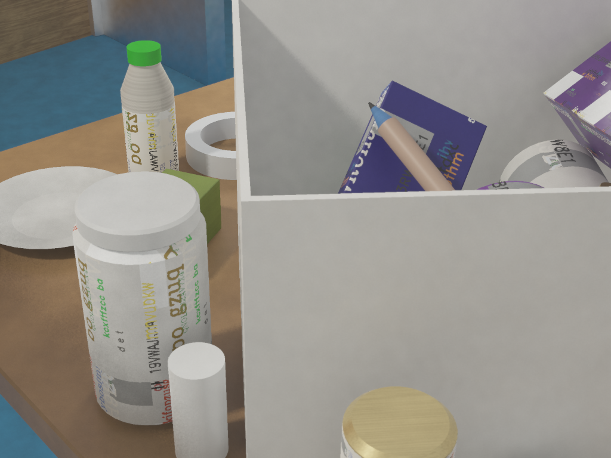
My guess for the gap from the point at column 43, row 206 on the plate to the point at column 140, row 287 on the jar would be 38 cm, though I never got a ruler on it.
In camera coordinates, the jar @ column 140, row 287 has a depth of 52.5 cm.
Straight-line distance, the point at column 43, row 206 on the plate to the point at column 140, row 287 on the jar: 33.2 cm.
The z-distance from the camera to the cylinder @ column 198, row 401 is 53 cm.
